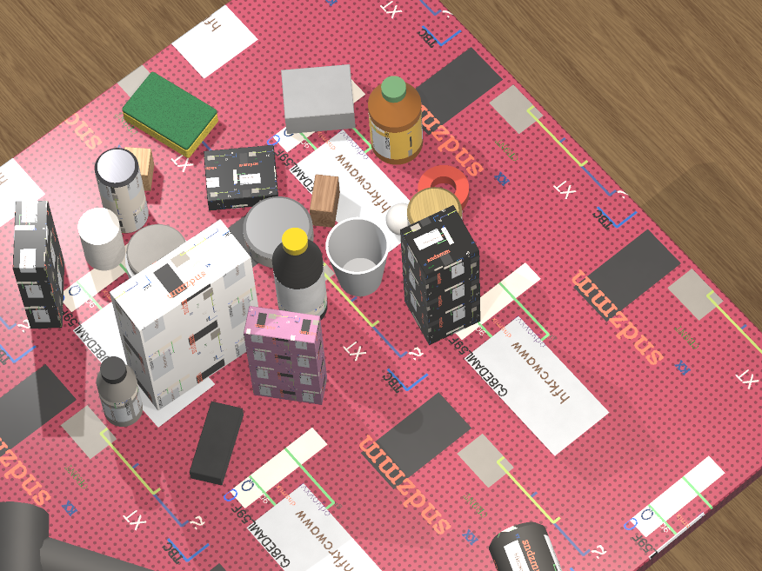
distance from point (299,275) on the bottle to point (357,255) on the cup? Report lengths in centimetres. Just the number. 17
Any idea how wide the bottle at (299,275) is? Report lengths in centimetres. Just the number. 6
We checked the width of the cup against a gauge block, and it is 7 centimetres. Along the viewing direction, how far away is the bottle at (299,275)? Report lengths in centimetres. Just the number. 402
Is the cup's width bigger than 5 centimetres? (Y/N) Y.
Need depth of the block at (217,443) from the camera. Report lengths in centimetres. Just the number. 405
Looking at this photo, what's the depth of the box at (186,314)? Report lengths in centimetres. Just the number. 393
